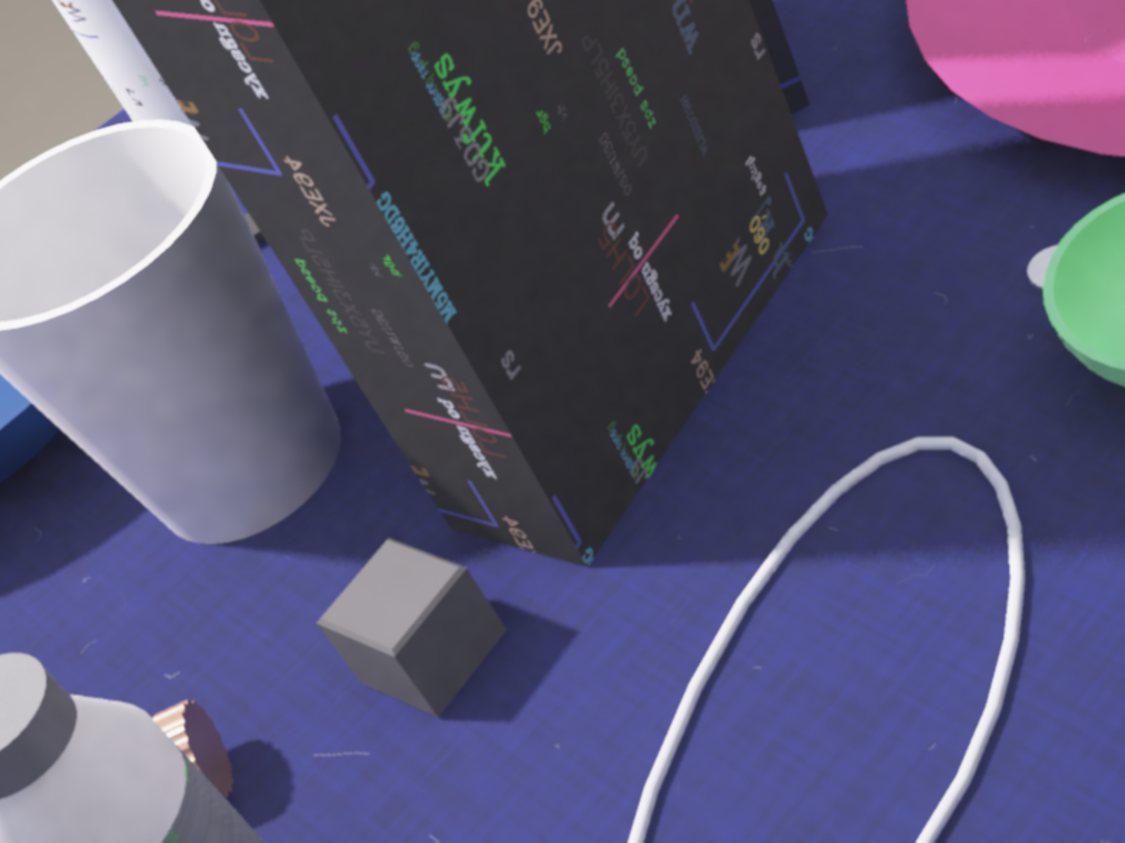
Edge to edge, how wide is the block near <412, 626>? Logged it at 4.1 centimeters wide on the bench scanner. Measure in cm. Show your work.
True size = 4.1 cm (from the question)
No estimate is needed, so the answer is 4.1 cm.
